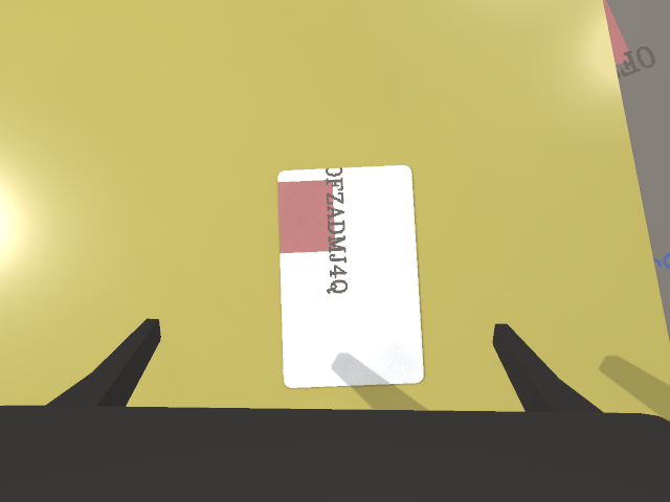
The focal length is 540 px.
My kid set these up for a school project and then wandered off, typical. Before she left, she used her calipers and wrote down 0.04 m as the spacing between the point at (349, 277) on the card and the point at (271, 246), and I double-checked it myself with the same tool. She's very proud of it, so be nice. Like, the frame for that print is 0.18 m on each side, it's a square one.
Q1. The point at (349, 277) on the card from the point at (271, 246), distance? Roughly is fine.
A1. 0.04 m

